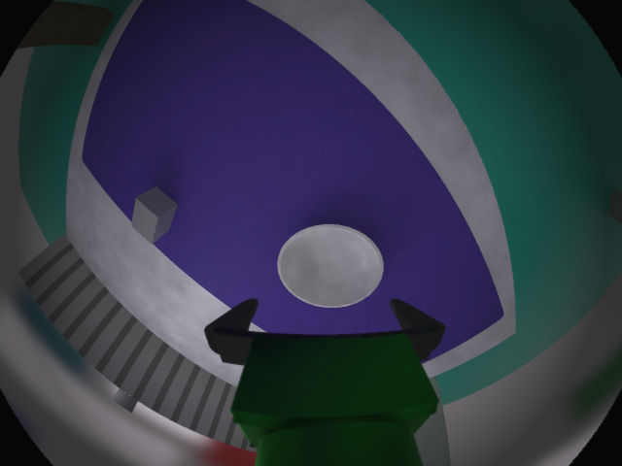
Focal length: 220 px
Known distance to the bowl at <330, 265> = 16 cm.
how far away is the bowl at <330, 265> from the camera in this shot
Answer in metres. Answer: 0.16 meters
